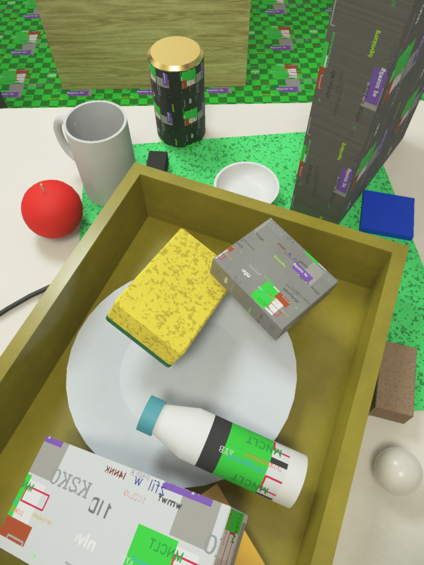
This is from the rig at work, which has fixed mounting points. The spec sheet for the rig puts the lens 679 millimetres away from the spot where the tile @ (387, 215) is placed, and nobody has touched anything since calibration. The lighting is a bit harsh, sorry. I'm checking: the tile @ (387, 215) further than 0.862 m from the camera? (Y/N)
N
